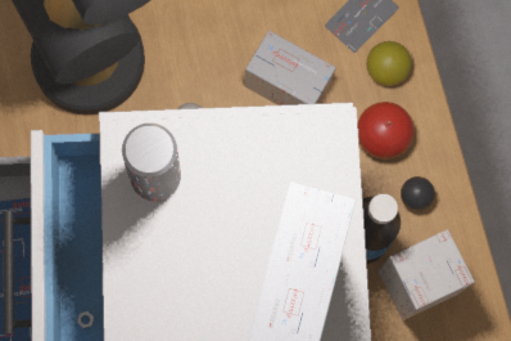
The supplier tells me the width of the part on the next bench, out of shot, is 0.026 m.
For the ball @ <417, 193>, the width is 0.04 m.
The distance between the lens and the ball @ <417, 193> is 1.74 m.
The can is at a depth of 1.35 m.
